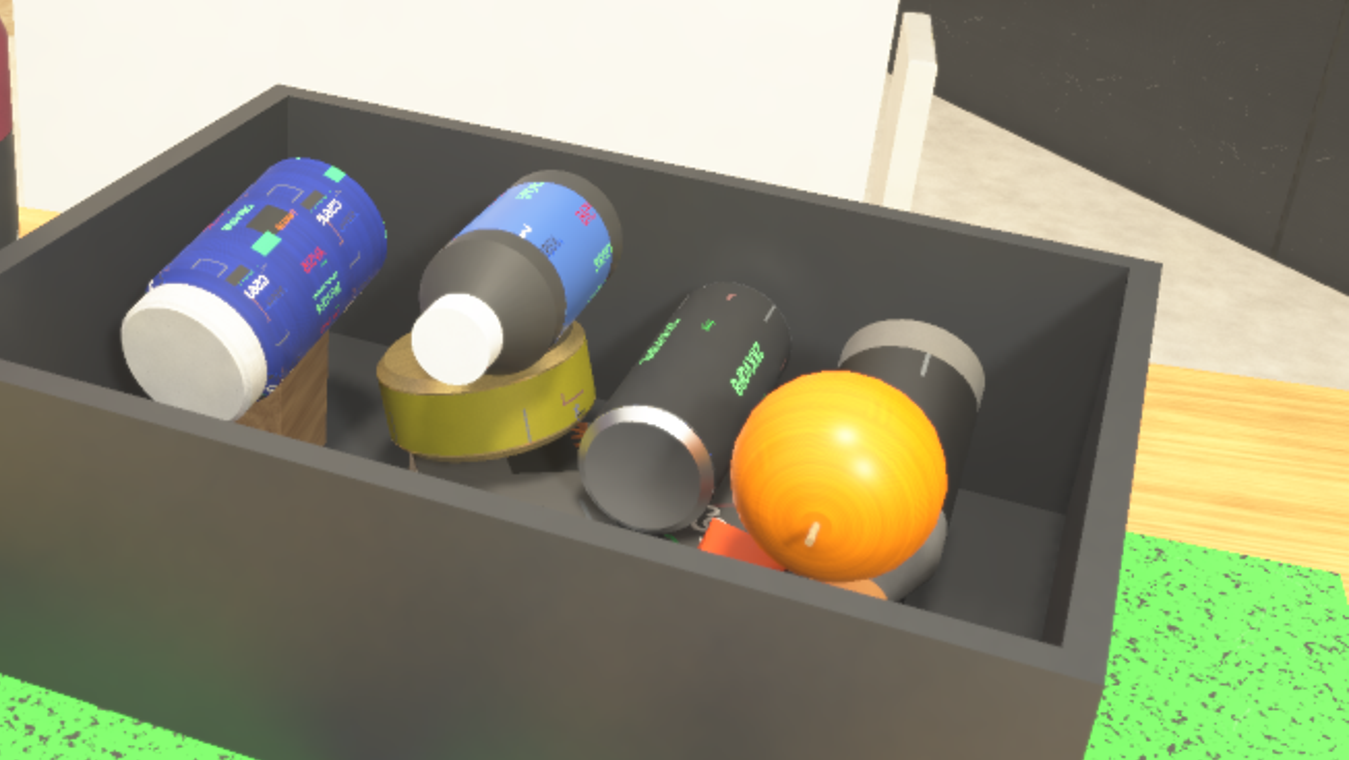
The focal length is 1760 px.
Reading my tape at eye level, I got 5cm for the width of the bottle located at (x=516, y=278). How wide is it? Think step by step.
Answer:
True span: about 5.0 cm, as given
Answer: 5.0 cm
